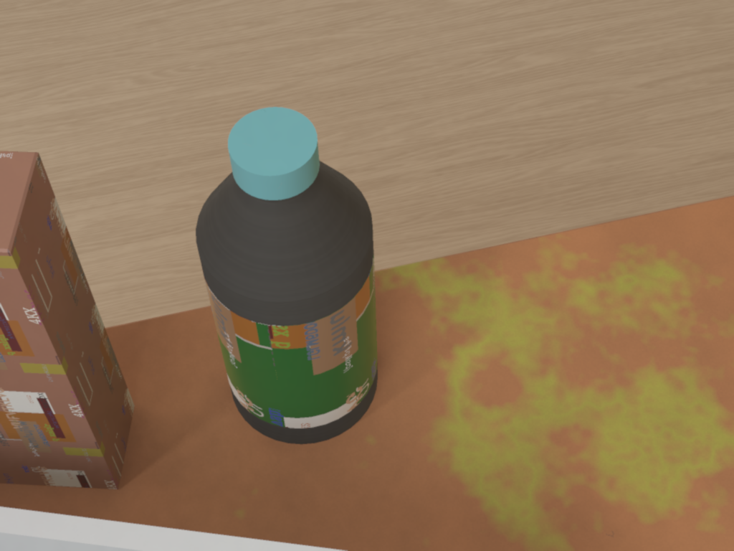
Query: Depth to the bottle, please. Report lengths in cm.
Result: 43.3
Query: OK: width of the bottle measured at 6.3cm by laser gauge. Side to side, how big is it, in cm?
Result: 6.3
